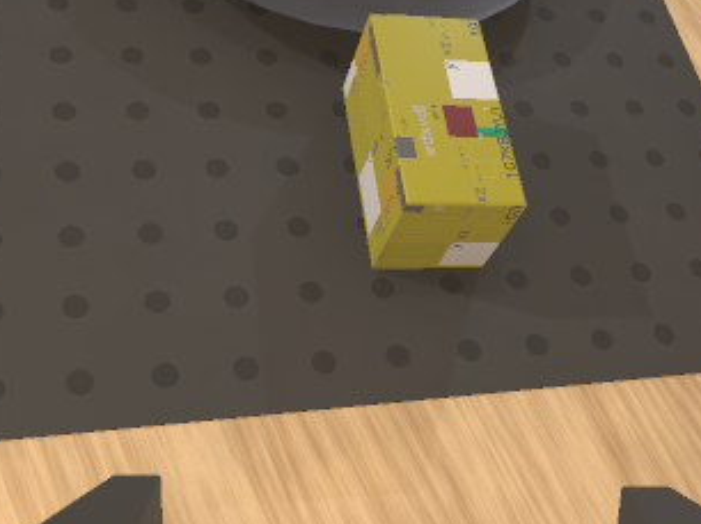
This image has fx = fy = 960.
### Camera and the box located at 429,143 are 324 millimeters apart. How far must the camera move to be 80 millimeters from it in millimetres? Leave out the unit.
244

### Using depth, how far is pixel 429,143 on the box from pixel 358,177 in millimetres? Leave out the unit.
47

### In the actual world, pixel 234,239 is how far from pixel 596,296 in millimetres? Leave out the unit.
138

